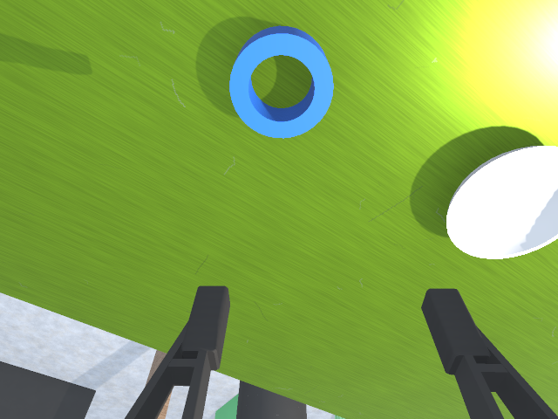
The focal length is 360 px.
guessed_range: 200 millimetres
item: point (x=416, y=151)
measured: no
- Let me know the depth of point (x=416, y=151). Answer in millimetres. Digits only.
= 213
